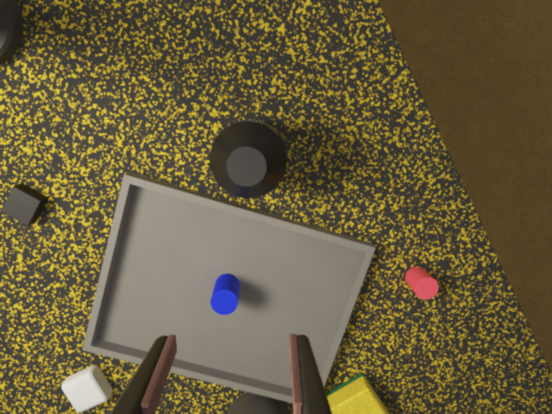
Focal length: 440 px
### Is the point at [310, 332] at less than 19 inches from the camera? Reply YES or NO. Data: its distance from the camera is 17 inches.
YES

